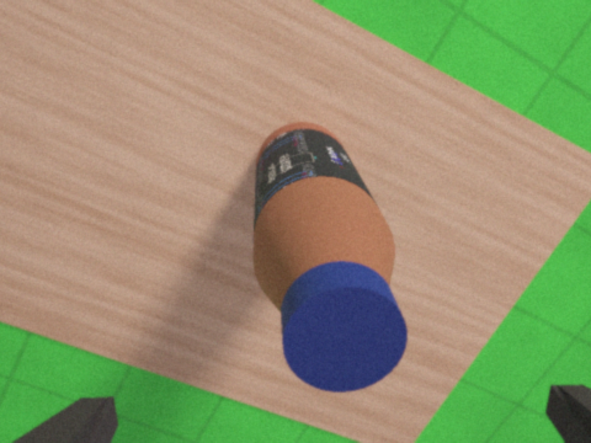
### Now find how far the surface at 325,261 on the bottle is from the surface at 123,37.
Approximately 15.6 cm.

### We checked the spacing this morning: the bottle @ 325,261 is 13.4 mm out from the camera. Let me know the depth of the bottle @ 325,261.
It looks closer to 13.4 cm, so I'd double-check that 13.4 mm.

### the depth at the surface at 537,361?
Estimated at 31.4 cm.

